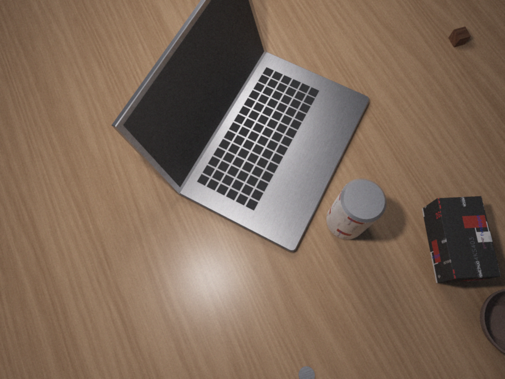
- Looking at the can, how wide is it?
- Roughly 6.1 centimetres.
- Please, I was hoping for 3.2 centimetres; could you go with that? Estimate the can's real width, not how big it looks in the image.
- Roughly 6.1 centimetres.
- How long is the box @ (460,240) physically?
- Roughly 12.8 centimetres.
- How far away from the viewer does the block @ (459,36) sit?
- Roughly 78.3 centimetres.
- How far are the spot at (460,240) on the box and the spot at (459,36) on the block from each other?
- Roughly 41.7 centimetres.
